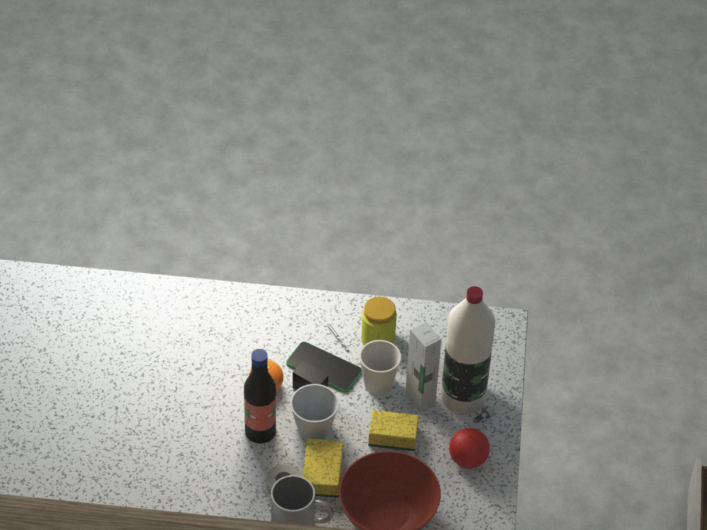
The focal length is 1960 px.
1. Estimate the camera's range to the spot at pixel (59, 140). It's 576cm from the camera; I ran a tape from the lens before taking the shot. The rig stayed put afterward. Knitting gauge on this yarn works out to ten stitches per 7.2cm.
576cm.
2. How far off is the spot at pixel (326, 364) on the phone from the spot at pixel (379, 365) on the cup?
Approximately 12cm.
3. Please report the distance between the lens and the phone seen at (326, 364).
Approximately 432cm.
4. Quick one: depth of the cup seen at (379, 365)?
Approximately 430cm.
